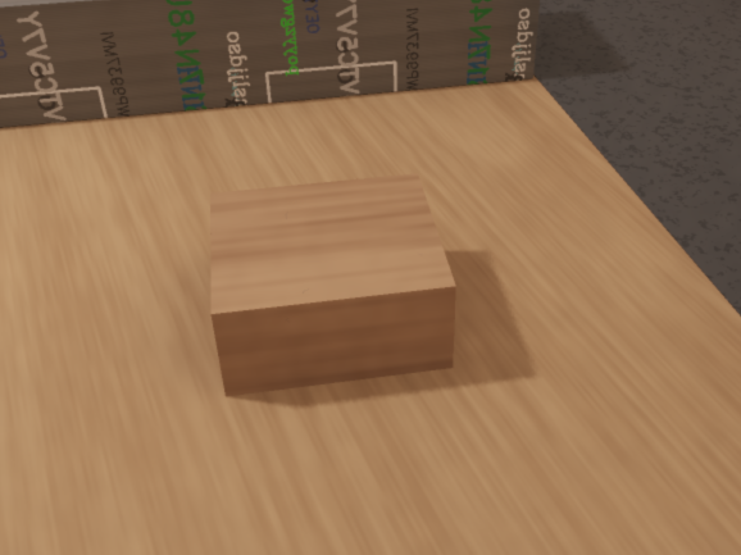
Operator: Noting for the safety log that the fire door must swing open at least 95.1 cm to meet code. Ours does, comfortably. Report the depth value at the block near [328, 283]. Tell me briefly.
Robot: Around 17.6 cm.
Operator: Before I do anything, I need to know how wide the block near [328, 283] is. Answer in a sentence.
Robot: I'd estimate 4.6 cm.
